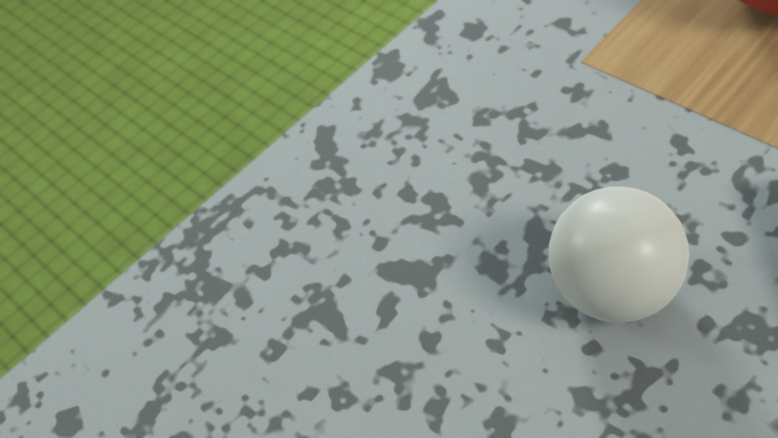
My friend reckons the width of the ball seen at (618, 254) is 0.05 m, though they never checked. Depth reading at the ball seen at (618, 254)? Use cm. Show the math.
True span ≈ 3.9 cm
Opposite edges: (549, 254), (689, 254)
Apparent span = 689 - 549 = 140 px
Focal length ≈ 900 px
Depth = focal length · true span / apparent span = 900 · 3.9 / 140 = 25.1 cm
